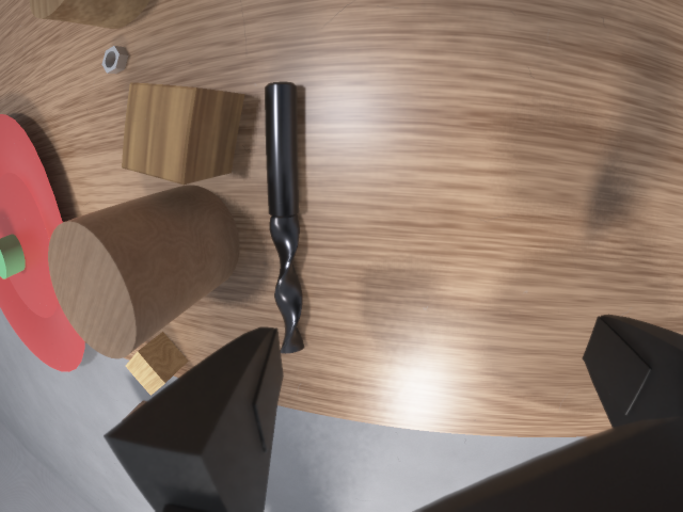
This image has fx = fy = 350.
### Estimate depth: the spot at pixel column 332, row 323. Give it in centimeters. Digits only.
15.4

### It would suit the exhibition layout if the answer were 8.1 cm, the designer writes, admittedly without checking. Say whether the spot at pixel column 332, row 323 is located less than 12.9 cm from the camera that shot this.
no

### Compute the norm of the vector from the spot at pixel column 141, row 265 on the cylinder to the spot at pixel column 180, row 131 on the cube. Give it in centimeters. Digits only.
4.6

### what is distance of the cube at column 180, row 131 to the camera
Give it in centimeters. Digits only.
10.5

